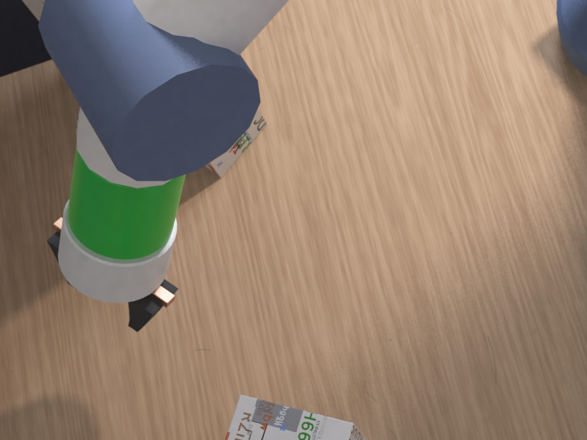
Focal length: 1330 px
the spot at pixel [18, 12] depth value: 52.9 inches.
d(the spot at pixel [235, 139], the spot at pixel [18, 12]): 24.5 inches.
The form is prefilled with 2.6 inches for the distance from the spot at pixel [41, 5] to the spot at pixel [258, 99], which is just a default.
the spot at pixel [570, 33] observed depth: 40.1 inches.
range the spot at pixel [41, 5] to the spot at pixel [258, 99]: 11.7 inches.
